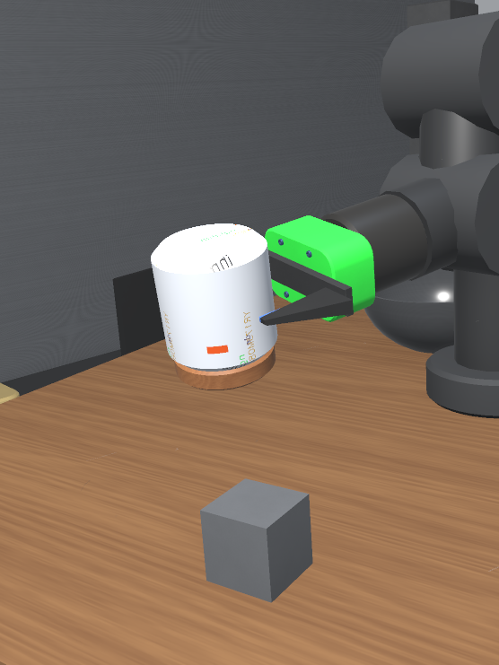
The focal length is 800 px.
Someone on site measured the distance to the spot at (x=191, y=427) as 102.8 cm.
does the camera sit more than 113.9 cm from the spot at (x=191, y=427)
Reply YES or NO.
NO.
